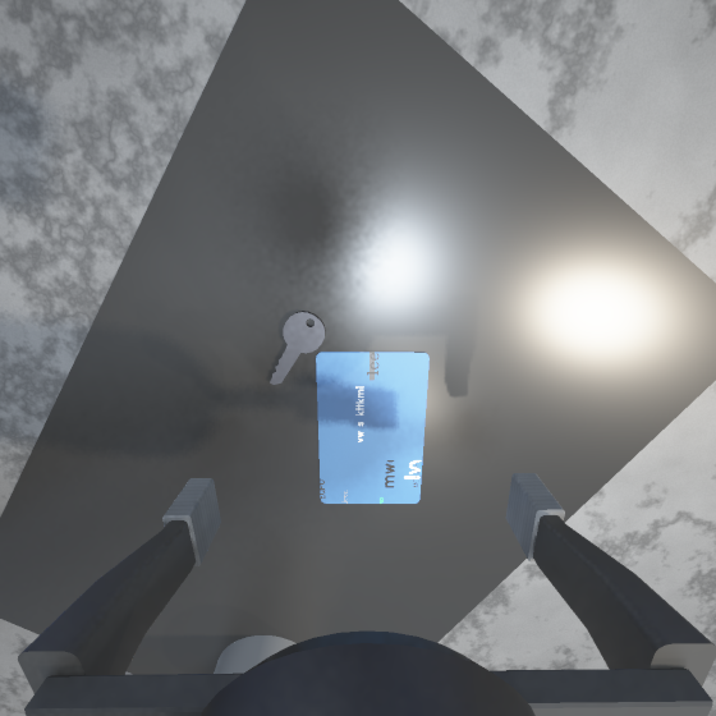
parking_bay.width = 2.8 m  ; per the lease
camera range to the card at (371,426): 0.176 m.
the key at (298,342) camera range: 0.16 m.
